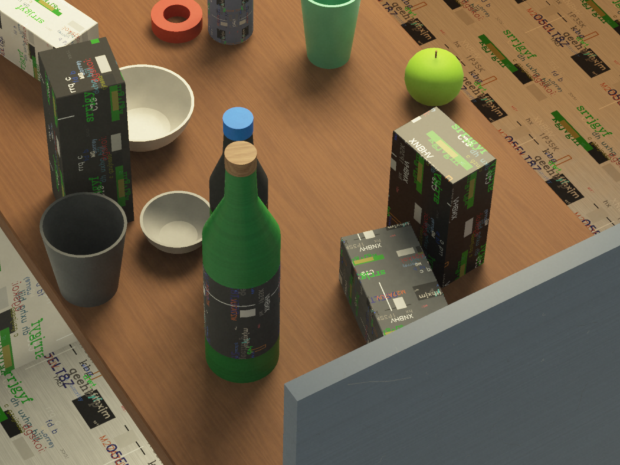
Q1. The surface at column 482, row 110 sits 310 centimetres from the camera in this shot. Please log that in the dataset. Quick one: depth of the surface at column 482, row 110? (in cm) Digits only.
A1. 310

